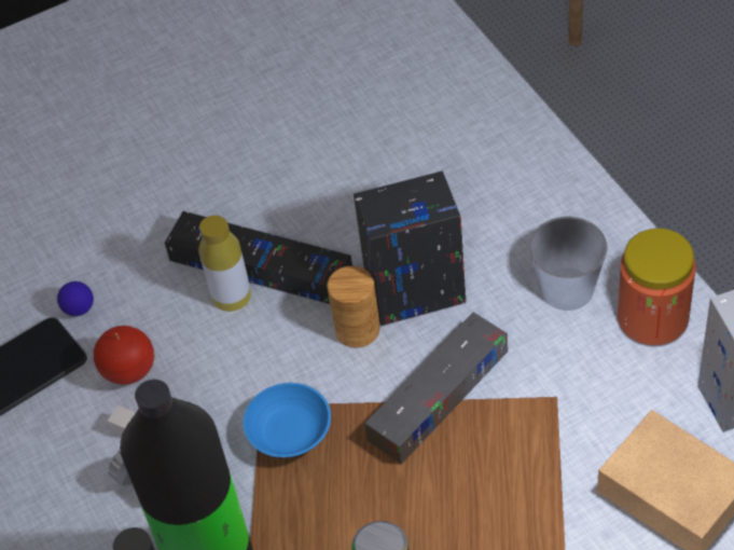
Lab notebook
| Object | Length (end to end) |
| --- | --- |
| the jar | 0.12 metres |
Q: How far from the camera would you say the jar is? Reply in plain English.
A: 1.59 metres.
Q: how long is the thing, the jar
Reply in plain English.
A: According to the information above, 0.12 metres.
